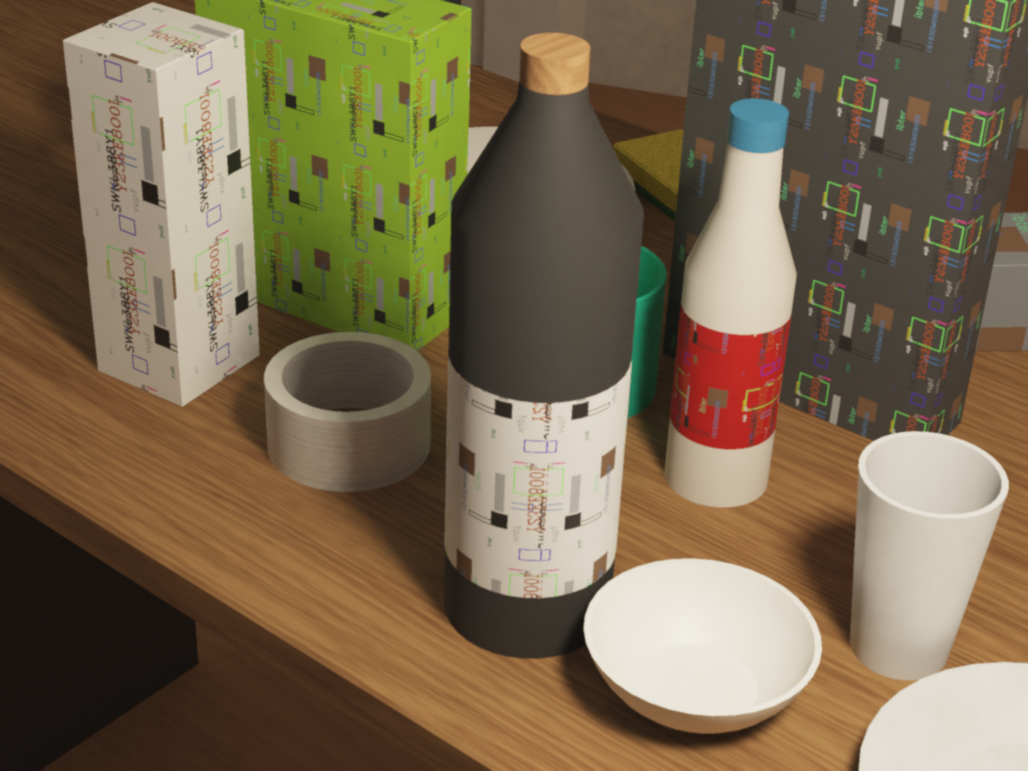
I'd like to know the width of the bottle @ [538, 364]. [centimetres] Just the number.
8.6

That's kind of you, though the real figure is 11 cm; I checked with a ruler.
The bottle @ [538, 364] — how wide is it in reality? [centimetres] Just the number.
11

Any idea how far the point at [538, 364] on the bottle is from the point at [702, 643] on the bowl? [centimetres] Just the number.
24.9

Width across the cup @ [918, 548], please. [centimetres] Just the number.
7.8

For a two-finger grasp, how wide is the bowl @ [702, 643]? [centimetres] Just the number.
14.4

